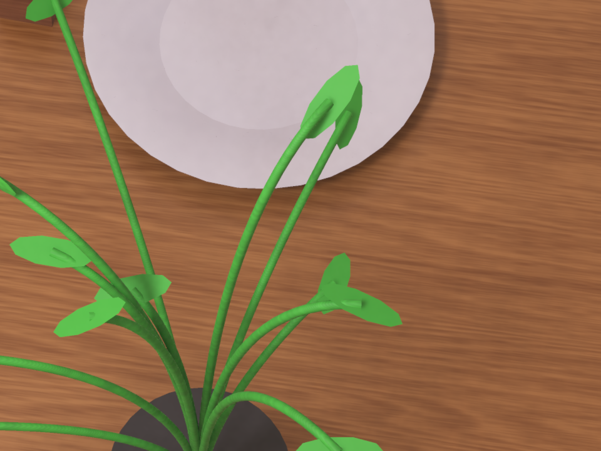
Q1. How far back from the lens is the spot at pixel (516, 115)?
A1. Its depth is about 120.4cm.

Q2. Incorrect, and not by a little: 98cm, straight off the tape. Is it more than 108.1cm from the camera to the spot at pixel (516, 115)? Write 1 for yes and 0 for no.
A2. 0

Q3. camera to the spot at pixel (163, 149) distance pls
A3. 95cm from the camera.

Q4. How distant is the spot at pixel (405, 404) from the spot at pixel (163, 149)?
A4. It comes to 16.2cm.

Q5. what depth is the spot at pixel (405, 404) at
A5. The depth is 91.7cm.

